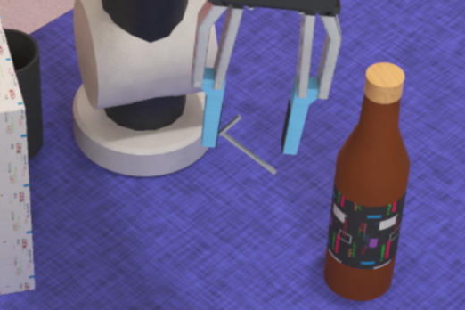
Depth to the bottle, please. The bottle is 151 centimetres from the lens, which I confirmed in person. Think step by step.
Distance from the camera = 151.0 cm (from the question)
Answer: 151.0 cm
